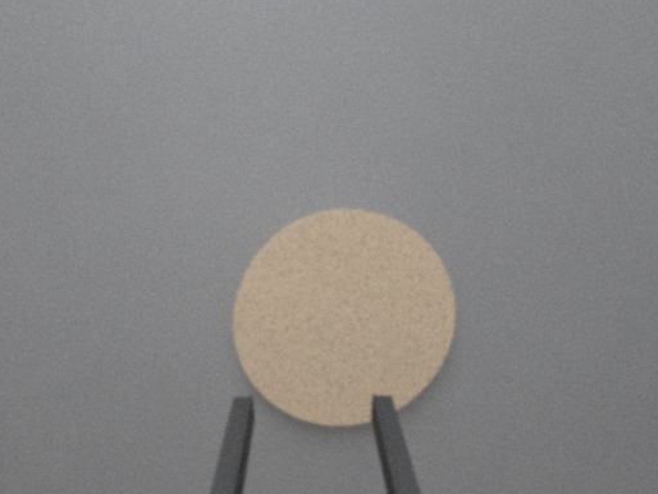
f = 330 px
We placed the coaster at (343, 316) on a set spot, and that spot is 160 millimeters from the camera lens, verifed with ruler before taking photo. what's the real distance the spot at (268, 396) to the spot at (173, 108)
~140 millimeters

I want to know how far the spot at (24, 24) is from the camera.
~121 millimeters

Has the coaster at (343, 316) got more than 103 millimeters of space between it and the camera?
Yes

